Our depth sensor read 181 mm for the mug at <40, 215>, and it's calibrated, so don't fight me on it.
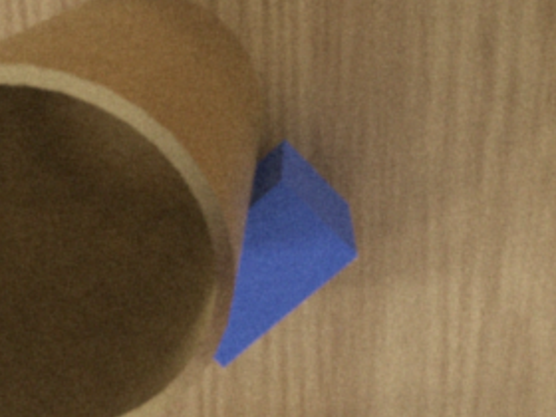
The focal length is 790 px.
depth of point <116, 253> 183 mm.
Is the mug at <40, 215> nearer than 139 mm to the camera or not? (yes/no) No.
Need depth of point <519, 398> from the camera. The camera is 229 mm from point <519, 398>.
